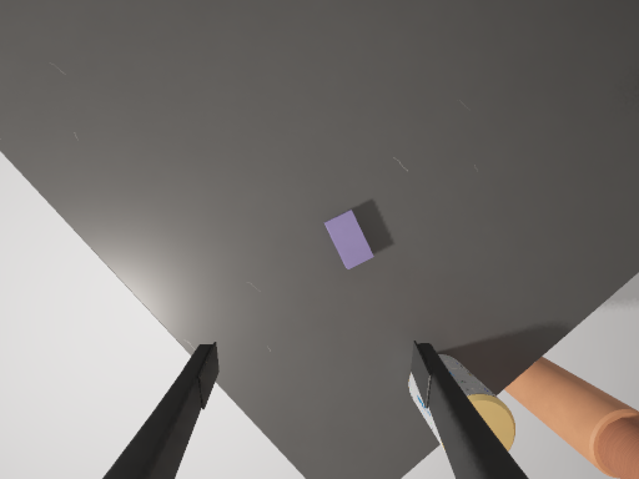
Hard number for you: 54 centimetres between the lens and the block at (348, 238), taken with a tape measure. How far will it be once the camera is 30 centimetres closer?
24 centimetres
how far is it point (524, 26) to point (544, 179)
24.7 centimetres
